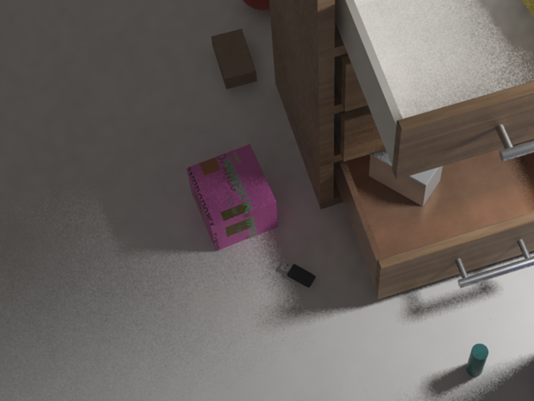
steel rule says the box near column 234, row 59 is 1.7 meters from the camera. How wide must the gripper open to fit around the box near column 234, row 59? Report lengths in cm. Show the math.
Distance = 170.0 cm (as stated)
Edges: (218, 63), (250, 53)
Apparent span = √((250 − 218)² + (63 − 53)²) = 34 px
Focal length ≈ 1230 px
Actual span = distance × apparent span / focal length = 170.0 × 34 / 1230 = 4.7 cm
